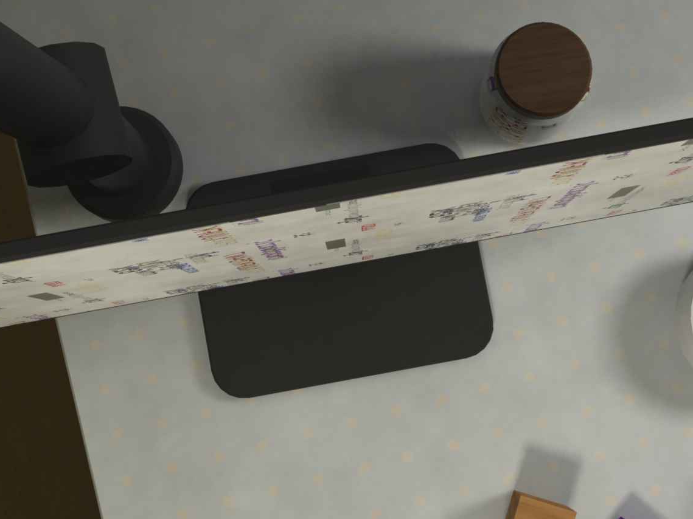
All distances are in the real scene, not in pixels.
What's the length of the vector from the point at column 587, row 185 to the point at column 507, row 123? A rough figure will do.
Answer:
25 centimeters.
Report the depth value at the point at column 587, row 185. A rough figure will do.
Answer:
65 centimeters.
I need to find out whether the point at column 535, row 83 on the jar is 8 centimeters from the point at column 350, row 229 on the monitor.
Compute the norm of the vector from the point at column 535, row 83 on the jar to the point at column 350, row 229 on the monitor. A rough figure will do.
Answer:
26 centimeters.
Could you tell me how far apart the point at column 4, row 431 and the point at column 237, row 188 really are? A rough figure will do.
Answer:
37 centimeters.
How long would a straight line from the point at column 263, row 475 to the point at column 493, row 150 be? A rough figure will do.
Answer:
31 centimeters.
